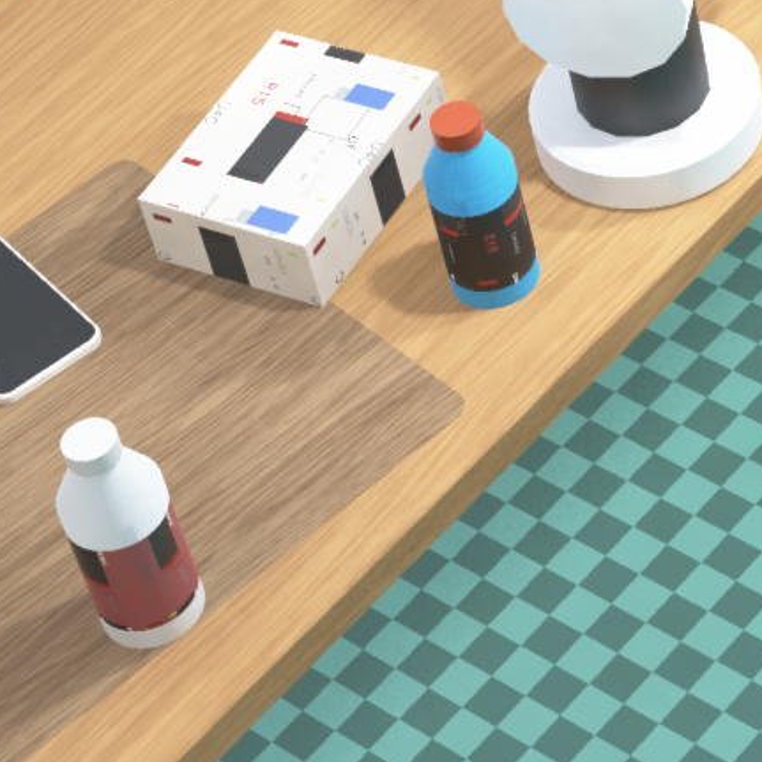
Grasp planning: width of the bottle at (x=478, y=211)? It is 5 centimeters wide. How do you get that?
Physical size = 5.0 cm, as given
So the width is 5.0 cm.
